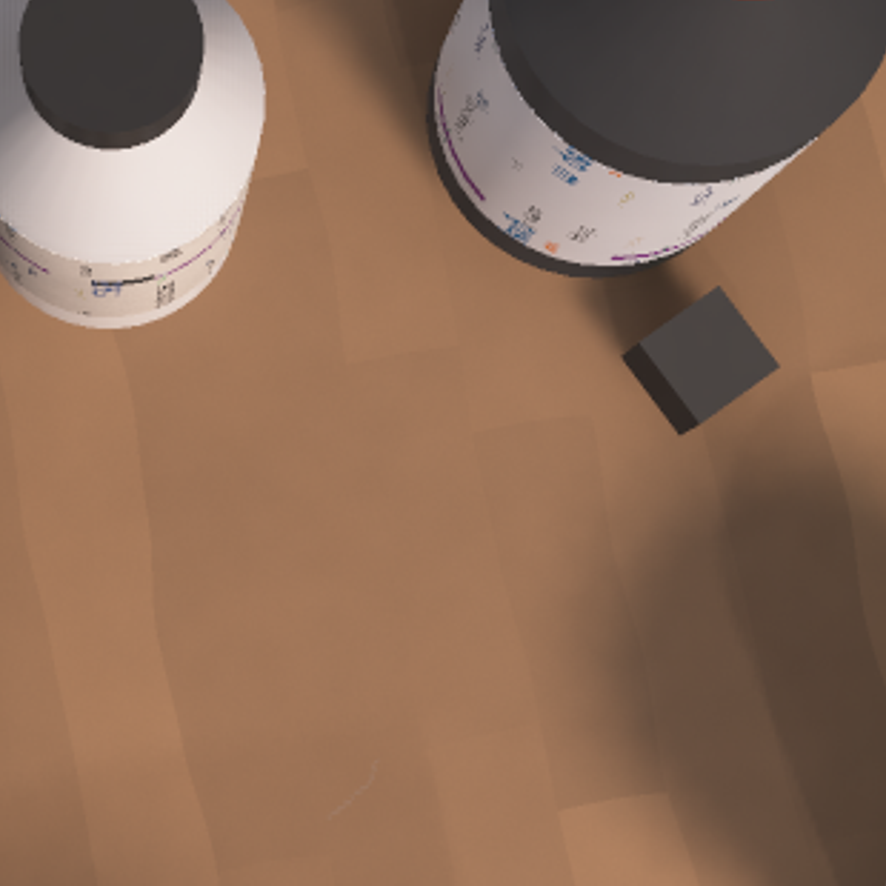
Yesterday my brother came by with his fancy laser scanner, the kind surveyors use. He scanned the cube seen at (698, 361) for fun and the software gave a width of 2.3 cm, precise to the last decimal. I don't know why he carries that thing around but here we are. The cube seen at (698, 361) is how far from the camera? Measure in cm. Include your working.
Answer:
True size ≈ 2.3 cm (your figure)
Opposite edges: (652, 395), (747, 326)
Size in pixels = sqrt((747 - 652)^2 + (395 - 326)^2) = 117 px
Focal length ≈ 2810 px
Distance from the camera = focal length * true size / size in pixels = 2810 * 2.3 / 117 = 55.2 cm
